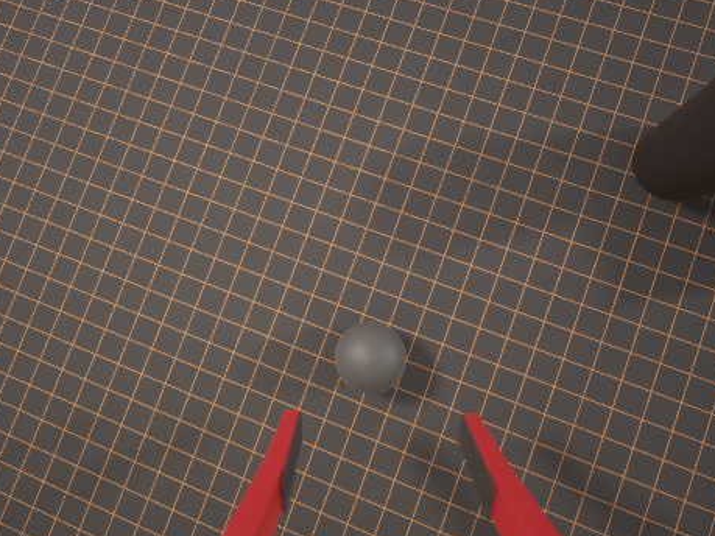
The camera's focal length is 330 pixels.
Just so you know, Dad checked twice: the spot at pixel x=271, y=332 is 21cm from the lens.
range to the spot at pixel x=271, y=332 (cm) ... 21
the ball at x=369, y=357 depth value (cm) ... 17
